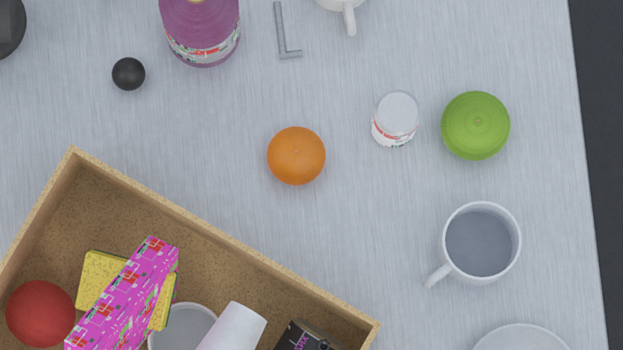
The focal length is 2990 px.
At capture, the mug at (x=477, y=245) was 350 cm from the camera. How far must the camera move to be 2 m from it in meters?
1.5 m.
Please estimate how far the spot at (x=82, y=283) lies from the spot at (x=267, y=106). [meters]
Approximately 0.32 m.
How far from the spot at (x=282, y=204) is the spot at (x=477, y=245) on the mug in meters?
Approximately 0.23 m.
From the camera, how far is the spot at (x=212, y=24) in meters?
Approximately 3.27 m.
